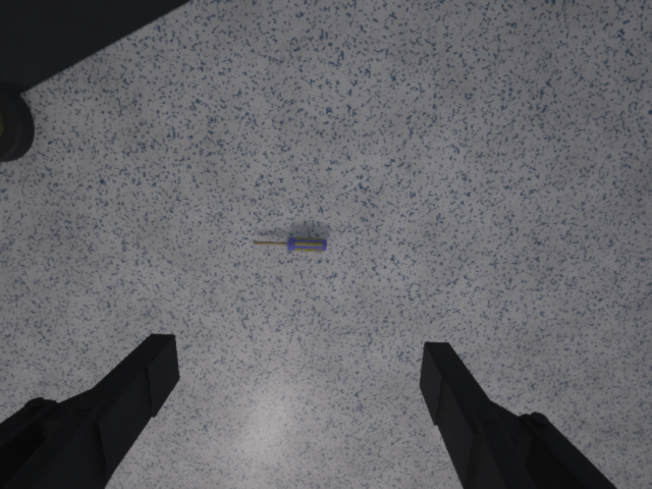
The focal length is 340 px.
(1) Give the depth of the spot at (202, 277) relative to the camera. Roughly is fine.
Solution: 17 in
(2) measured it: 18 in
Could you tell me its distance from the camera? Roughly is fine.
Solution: 18 in
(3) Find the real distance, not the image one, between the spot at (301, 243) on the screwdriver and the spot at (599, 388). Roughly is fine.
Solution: 20 in
